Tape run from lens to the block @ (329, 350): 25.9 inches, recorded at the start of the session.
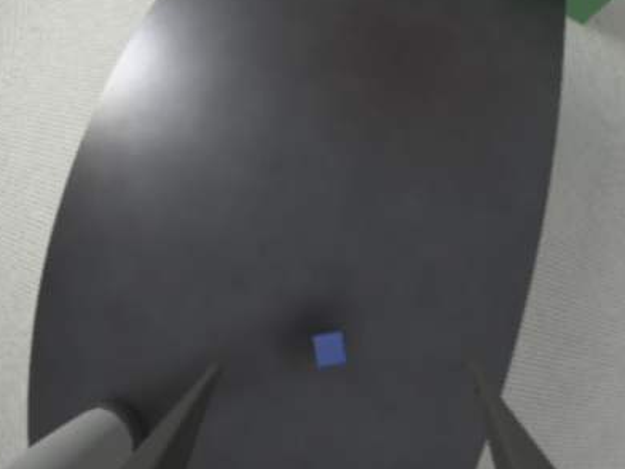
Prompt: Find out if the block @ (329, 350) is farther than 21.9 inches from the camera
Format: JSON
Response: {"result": true}

